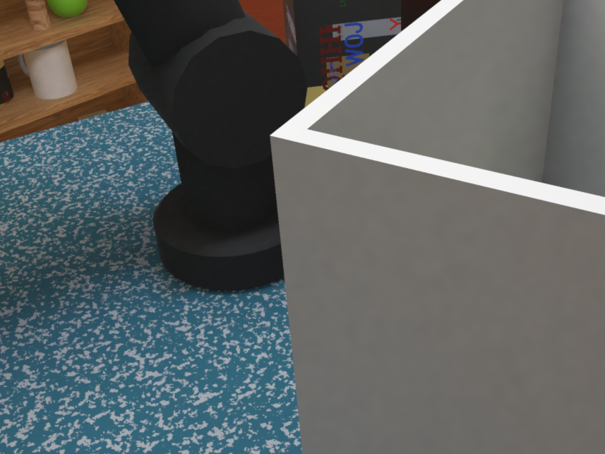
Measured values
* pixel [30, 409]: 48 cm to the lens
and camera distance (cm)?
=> 48 cm
